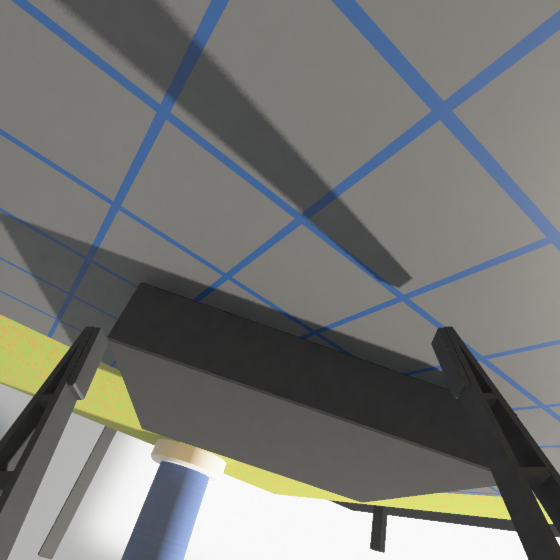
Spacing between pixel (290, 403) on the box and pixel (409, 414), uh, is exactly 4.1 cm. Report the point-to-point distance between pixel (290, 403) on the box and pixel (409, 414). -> 4.1 cm
